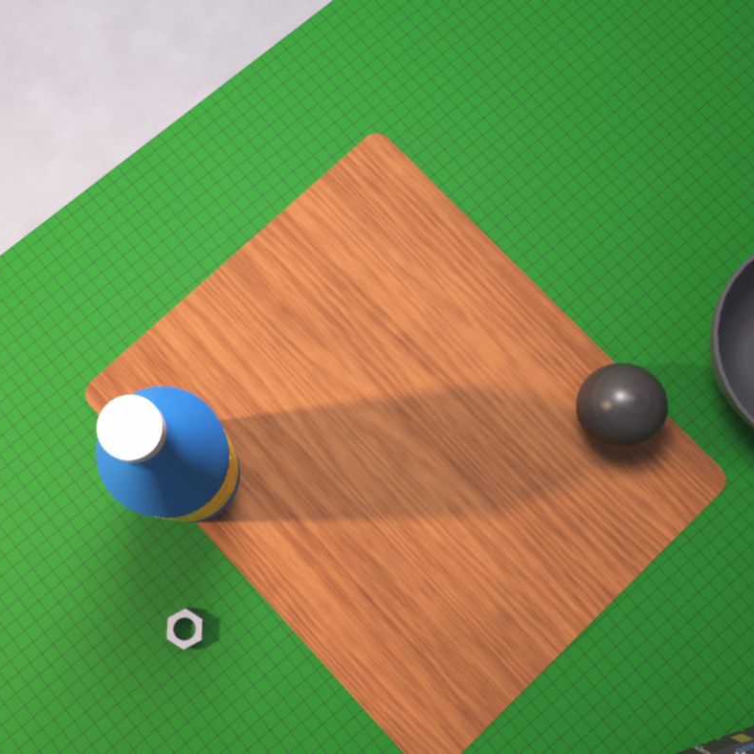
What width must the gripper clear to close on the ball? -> 6.2 centimeters.
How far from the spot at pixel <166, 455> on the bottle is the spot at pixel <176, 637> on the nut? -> 27 centimeters.
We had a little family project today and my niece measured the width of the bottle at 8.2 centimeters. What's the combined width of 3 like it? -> 24.6 centimeters.
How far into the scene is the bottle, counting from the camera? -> 47.6 centimeters.
